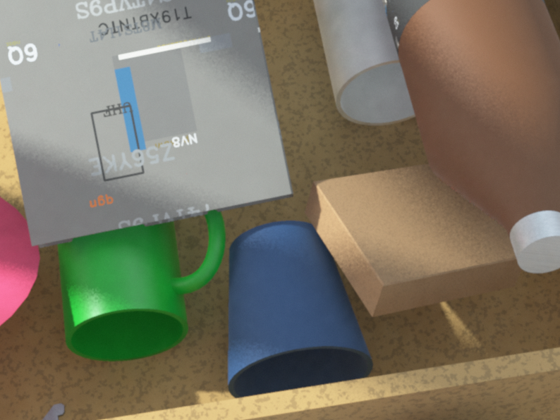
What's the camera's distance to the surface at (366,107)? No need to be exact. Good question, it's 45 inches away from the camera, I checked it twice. 45 inches
